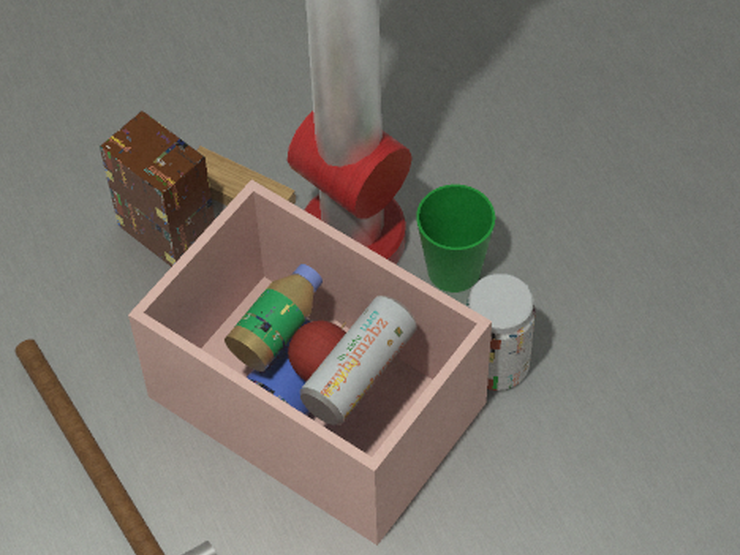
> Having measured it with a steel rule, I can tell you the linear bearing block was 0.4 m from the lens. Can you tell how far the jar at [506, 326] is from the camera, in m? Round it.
1.9 m
